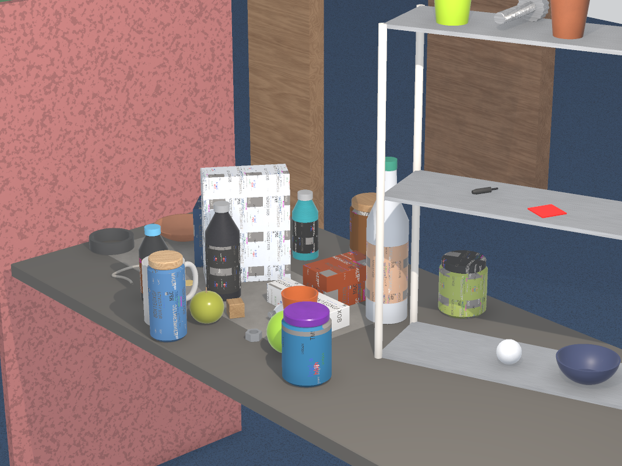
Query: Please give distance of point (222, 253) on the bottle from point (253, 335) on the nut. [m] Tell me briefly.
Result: Looks like 0.2 m.
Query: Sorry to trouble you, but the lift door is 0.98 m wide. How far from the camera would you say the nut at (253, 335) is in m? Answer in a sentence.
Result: It's 2.6 m away.
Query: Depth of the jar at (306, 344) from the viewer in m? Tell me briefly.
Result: About 2.41 m from the camera.
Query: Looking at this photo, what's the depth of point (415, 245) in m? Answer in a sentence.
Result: I'd say 2.61 m.
